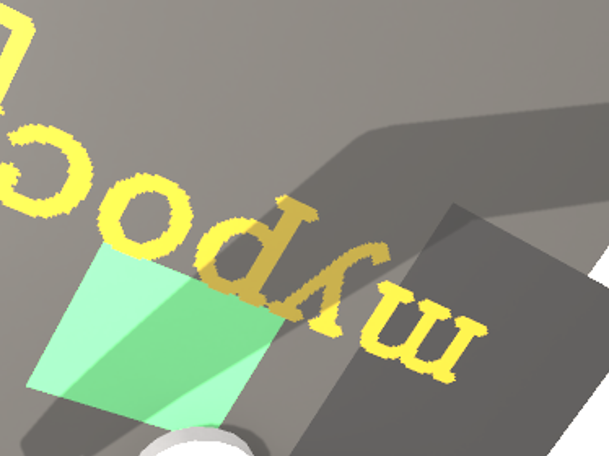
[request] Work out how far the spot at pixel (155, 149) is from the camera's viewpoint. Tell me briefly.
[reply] It's about 10.1 cm away.
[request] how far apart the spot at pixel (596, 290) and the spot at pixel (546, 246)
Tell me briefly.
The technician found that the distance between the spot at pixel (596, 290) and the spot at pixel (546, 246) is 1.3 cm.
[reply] It comes to 1.3 cm.
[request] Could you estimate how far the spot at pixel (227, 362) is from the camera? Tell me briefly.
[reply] Depth: 11.1 cm.
